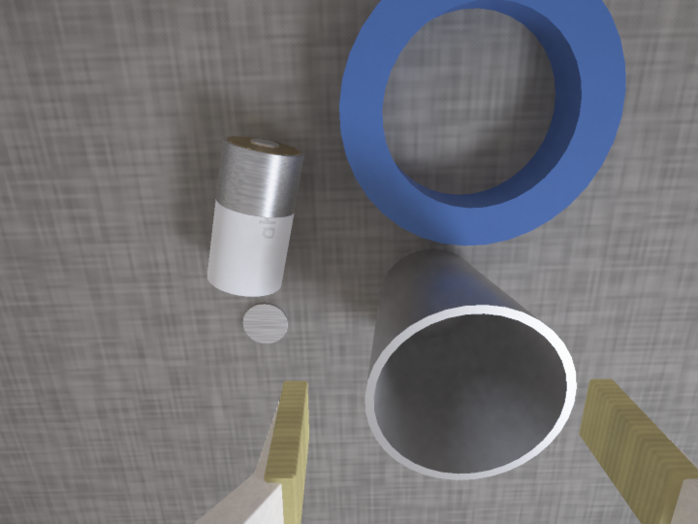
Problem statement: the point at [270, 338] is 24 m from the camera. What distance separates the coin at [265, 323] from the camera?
24 cm
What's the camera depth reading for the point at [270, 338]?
24 m can't be right. It looks like about 24 cm.
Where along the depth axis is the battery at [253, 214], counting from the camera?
19 cm
